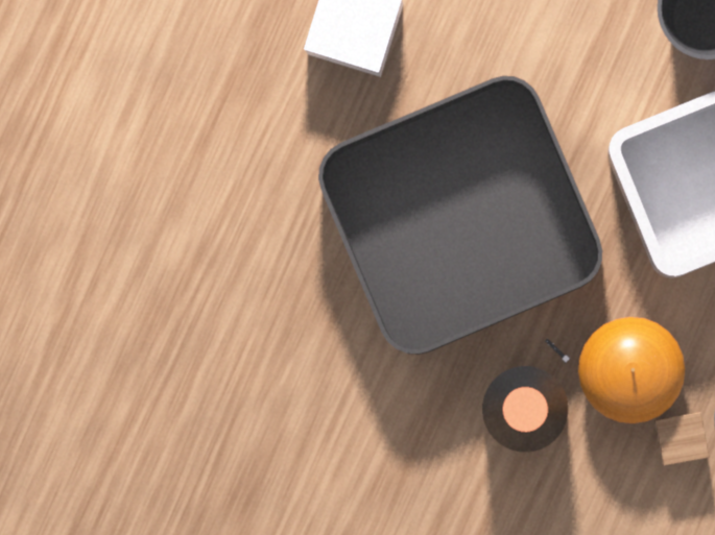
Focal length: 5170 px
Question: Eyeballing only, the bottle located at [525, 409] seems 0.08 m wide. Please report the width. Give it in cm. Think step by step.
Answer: Depth ≈ 357.3 cm
Endpoints: (487, 428), (563, 390)
Apparent size = √((563 - 487)² + (428 - 390)²) = 85 px
Actual size = depth · apparent size / focal length = 357.3 · 85 / 5170 = 5.9 cm
